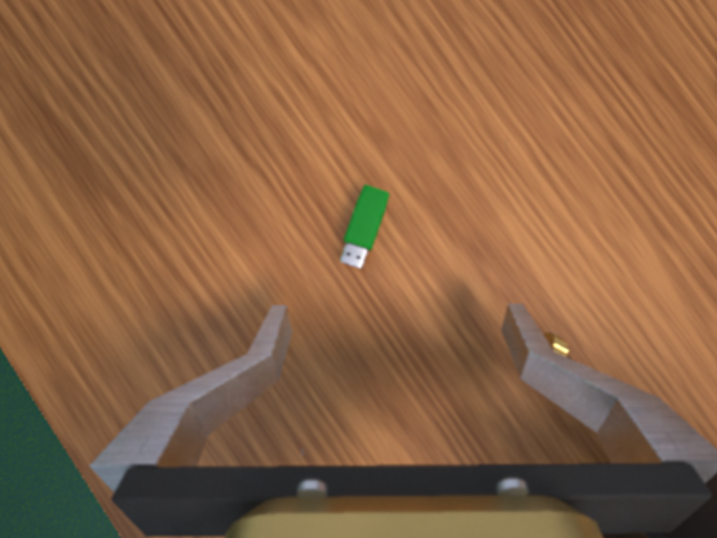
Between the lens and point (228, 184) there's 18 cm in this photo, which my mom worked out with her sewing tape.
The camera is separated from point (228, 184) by 18 cm.
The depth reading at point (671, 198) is 17 cm.
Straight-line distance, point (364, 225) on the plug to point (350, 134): 5 cm.
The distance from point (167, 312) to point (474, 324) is 15 cm.
